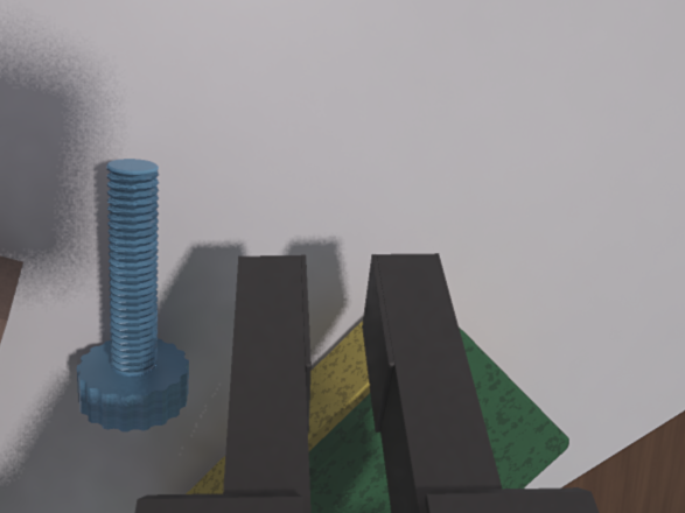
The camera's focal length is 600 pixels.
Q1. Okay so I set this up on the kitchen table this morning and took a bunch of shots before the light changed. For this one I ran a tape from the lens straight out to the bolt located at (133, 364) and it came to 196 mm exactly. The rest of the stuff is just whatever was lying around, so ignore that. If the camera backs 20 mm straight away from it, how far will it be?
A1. 216 mm.

